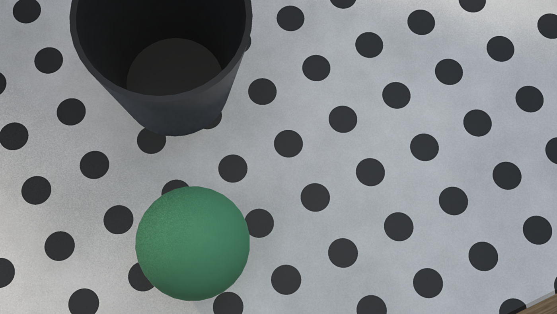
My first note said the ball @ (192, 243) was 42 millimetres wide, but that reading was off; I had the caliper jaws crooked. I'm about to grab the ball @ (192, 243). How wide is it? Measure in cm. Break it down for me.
Depth ~ 46.1 cm
Edges: (135, 243), (249, 243)
Apparent span = 249 - 135 = 114 px
Focal length ~ 950 px
Physical span = depth * apparent span / focal length = 46.1 * 114 / 950 = 5.5 cm
